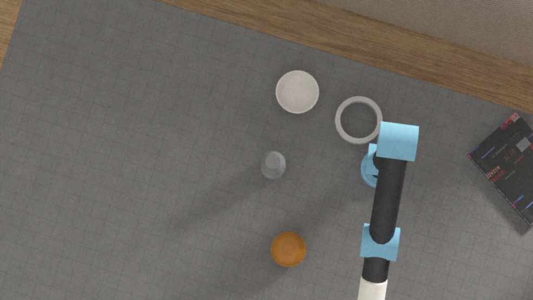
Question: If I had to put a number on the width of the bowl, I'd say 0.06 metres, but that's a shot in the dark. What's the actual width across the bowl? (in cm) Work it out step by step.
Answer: Distance from the camera ~ 383.2 cm
Edge pixels: (282, 76), (312, 106)
Size in the image = sqrt((312 - 282)**2 + (106 - 76)**2) = 42 px
Focal length ~ 1890 px
True size = distance from the camera * size in the image / focal length = 383.2 * 42 / 1890 = 8.5 cm
